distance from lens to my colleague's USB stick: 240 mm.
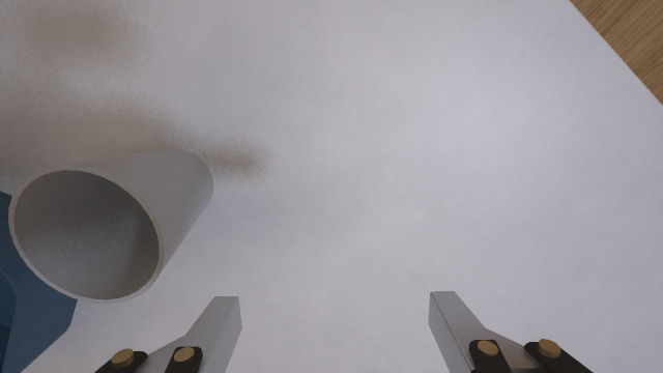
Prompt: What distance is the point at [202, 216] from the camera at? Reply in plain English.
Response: The point at [202, 216] sits about 285 mm away.

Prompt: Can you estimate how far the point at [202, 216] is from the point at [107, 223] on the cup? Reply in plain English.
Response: Approximately 73 mm.

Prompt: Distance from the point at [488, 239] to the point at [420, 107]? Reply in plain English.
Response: About 138 mm apart.

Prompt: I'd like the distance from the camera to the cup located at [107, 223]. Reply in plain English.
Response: Looks like 230 mm.

